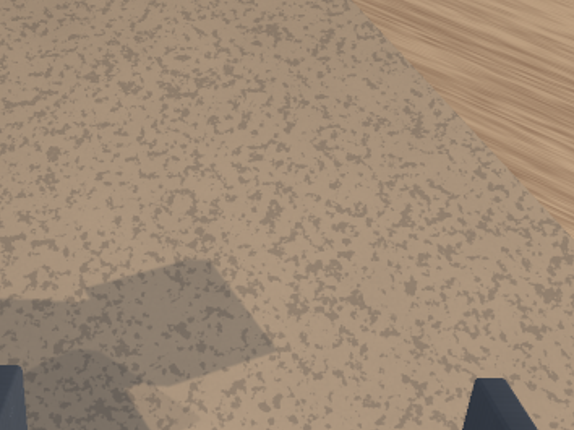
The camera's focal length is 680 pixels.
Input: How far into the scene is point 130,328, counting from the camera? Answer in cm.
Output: It's about 14 cm away.
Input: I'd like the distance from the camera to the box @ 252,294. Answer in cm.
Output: 15 cm from the camera.
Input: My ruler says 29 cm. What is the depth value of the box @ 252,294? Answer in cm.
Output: The answer is 29 cm.
